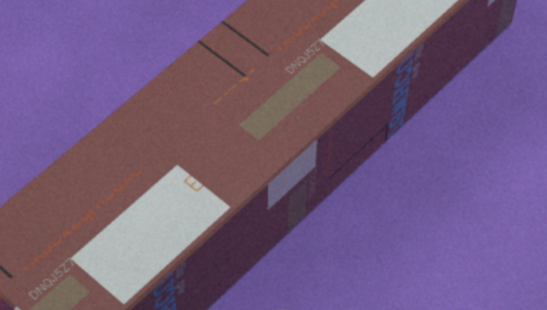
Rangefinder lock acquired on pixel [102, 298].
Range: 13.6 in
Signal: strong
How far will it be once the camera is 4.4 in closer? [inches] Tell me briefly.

Going by the figure you gave, it's 9.2 in.

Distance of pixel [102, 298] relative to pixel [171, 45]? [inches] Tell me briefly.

I get 4.2 in.

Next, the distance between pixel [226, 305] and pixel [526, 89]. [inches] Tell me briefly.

Straight line: 4.2 in.

